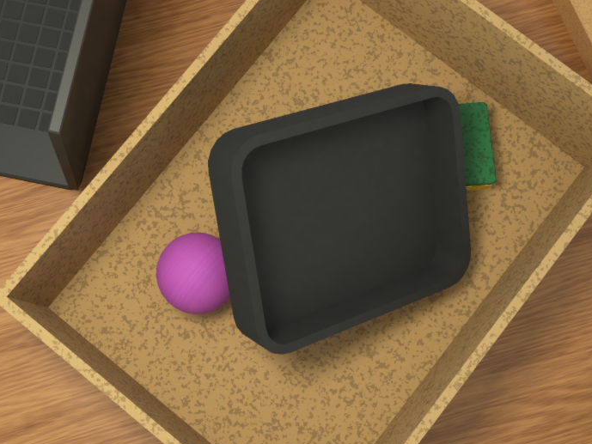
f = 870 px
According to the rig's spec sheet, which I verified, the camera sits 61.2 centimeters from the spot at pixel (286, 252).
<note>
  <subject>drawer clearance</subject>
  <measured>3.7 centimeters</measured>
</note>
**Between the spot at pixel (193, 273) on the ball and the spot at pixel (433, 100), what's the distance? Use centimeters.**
21.4 centimeters

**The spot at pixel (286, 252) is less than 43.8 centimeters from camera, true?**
Nope

